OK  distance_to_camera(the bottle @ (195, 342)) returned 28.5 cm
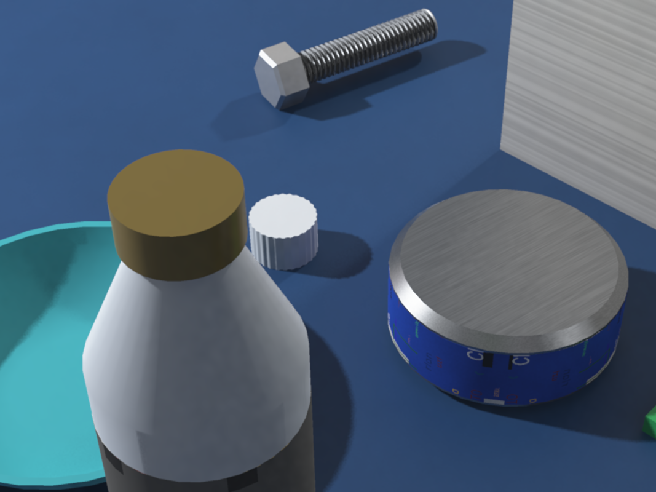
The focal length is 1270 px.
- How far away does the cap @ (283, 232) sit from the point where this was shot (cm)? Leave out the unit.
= 49.3
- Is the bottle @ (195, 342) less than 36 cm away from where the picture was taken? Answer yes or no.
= Yes
